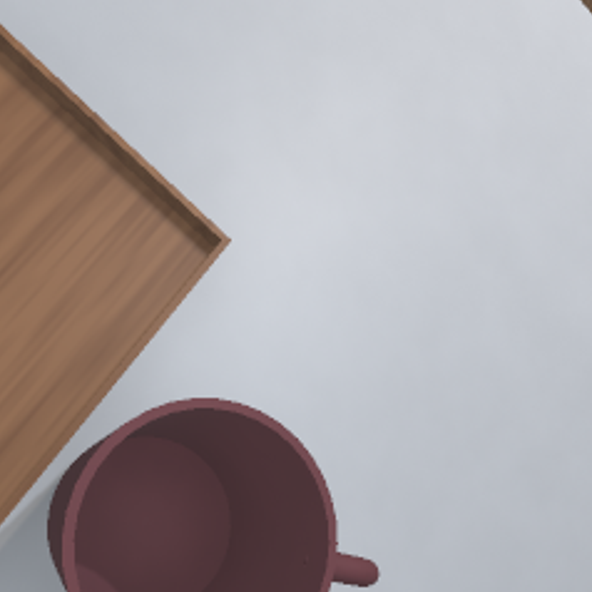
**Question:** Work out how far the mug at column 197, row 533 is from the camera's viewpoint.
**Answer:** 212 mm.

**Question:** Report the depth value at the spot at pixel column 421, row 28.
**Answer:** 377 mm.

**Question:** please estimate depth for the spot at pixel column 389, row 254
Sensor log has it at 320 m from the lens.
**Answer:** I think there's been a mix-up: it looks like 317 mm, not 320 m.

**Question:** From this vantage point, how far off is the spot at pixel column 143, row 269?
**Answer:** 244 mm.

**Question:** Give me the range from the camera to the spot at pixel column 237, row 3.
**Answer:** 319 mm.

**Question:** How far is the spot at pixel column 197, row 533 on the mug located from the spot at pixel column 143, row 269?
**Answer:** 119 mm.

